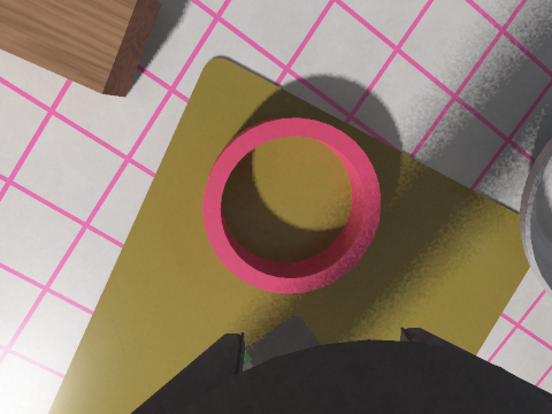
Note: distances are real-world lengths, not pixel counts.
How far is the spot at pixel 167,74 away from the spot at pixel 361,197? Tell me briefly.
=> approx 0.122 m
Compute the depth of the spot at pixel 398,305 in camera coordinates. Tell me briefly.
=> About 0.266 m from the camera.
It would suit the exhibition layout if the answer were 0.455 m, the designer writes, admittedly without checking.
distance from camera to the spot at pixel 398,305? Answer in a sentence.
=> The spot at pixel 398,305 sits about 0.266 m away.
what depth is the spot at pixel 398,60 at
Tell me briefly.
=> 0.234 m or so.
